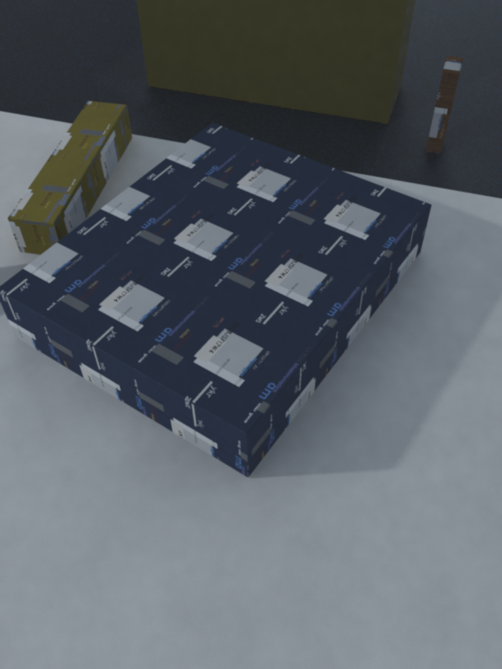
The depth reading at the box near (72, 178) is 24 inches.
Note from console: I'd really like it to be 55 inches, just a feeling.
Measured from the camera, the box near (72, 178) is 24 inches away.
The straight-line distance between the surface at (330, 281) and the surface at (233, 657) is 10 inches.
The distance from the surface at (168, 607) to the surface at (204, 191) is 13 inches.
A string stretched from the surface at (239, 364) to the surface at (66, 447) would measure 5 inches.
